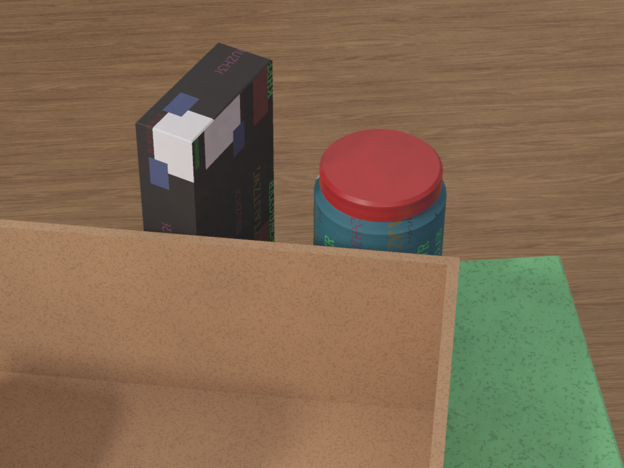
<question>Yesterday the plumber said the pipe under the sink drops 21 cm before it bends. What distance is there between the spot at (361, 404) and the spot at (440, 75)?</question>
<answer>Going straight from the spot at (361, 404) to the spot at (440, 75) covers 134.5 cm.</answer>
